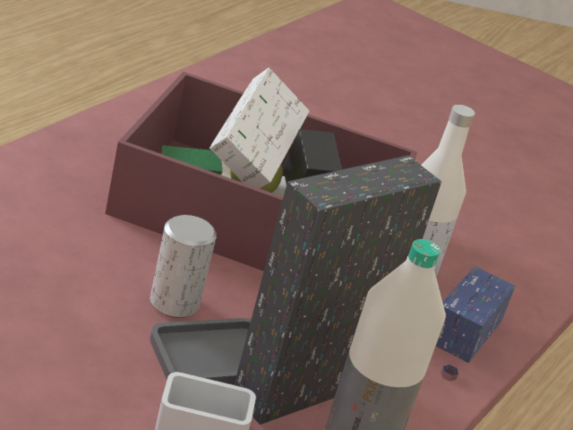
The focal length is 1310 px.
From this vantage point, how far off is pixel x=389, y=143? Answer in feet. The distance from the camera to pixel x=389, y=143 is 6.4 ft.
6.4 ft
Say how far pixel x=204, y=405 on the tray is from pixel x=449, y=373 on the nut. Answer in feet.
around 1.1 ft
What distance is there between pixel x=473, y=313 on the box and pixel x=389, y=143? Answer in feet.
around 1.1 ft
